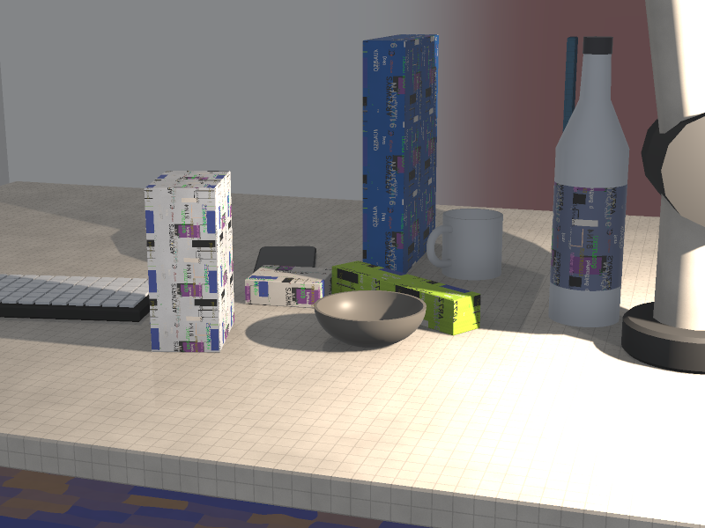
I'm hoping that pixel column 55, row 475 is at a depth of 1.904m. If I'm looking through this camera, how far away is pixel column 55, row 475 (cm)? Looks like 270.7 centimeters.
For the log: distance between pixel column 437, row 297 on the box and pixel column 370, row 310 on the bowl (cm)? Around 7.3 centimeters, point to point.
